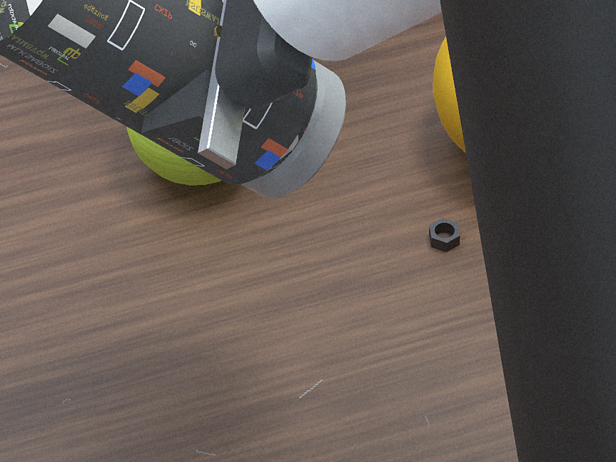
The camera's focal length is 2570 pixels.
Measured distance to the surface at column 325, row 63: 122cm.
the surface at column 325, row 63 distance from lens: 122cm
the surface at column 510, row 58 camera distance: 69cm
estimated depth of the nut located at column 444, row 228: 115cm
